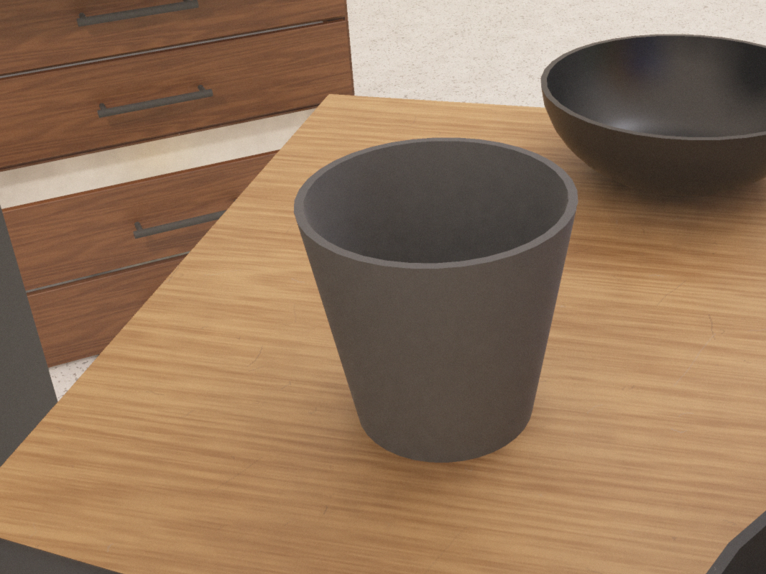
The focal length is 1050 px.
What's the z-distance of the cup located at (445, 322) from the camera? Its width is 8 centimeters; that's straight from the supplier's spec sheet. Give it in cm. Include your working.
Real size = 8.0 cm (your figure)
Opposite edges: (331, 331), (565, 257)
Apparent size = sqrt((565 - 331)^2 + (331 - 257)^2) = 245 px
Distance from the camera = focal length * real size / apparent size = 1050 * 8.0 / 245 = 34.3 cm
